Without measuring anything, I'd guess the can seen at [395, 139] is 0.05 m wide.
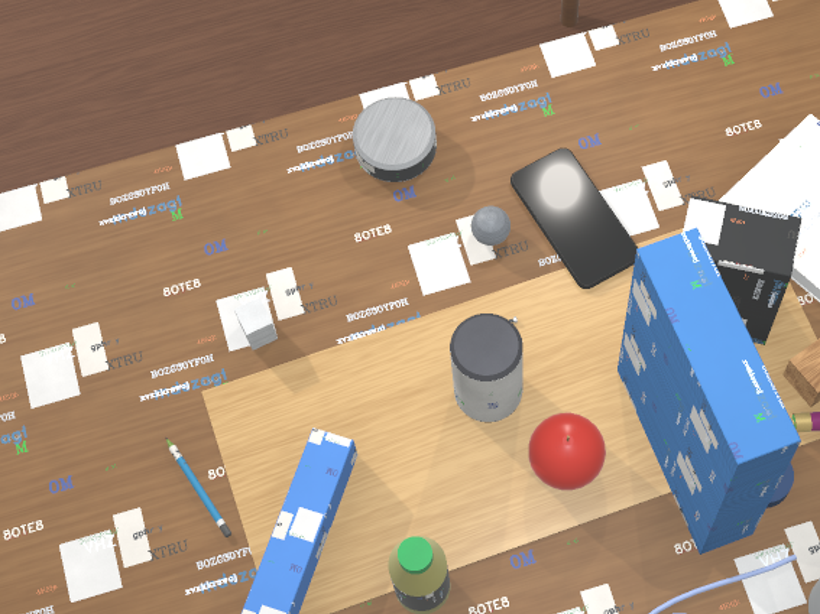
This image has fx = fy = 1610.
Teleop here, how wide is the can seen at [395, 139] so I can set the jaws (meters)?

0.08 m.

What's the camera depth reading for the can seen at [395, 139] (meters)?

1.64 m.

